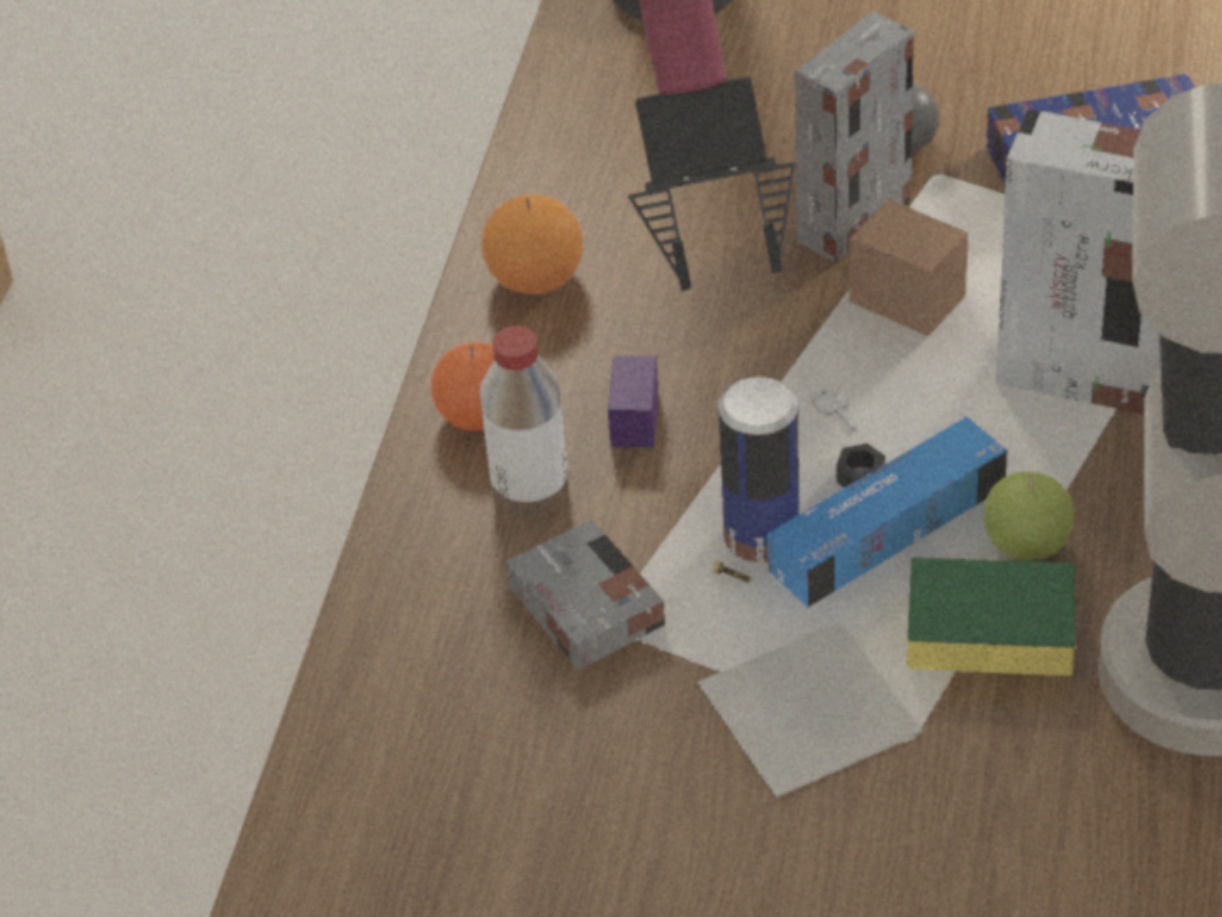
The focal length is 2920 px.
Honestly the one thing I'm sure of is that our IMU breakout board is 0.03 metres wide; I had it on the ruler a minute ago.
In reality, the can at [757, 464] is 0.05 metres wide.
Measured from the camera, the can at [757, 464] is 1.94 metres away.
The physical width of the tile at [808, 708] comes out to 0.11 metres.
